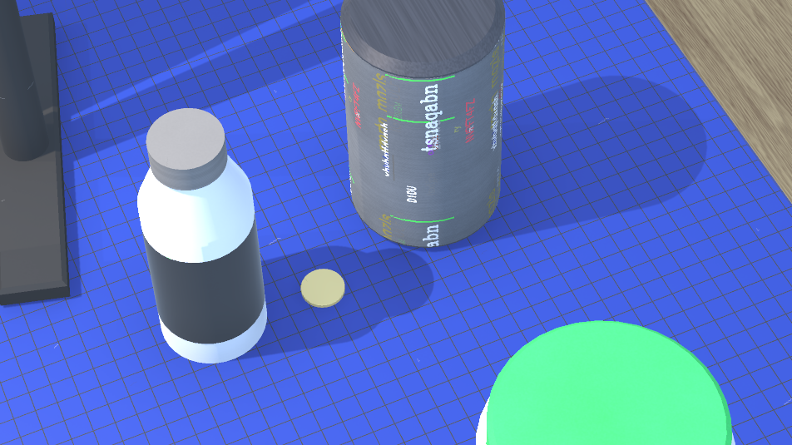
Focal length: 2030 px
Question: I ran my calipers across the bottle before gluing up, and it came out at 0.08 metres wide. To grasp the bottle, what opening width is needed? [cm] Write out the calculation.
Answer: Actual size = 8.0 cm (given)
So the width is 8.0 cm.
